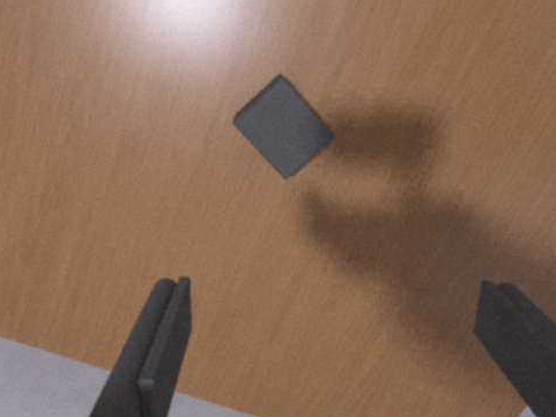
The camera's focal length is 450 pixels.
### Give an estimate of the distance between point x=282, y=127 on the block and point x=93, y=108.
15.5 centimetres

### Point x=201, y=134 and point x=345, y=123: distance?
11.7 centimetres

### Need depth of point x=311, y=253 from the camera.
40.3 centimetres

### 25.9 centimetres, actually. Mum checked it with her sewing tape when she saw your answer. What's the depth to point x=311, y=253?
25.9 centimetres

